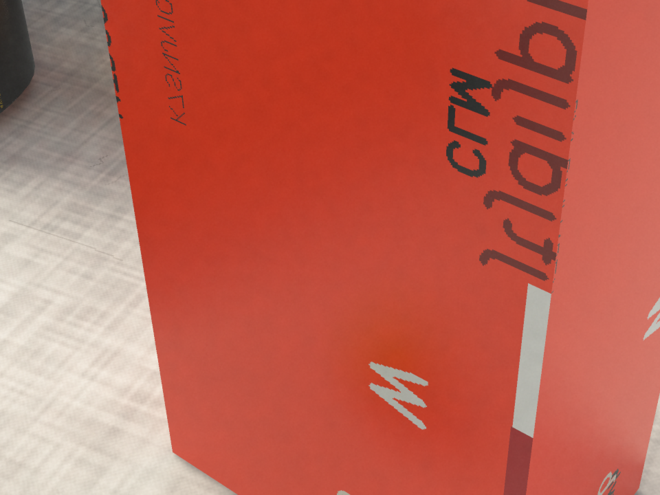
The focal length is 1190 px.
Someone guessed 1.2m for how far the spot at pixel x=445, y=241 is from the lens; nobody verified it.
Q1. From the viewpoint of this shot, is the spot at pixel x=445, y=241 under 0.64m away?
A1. yes

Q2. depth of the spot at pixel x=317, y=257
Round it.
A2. approximately 0.23m

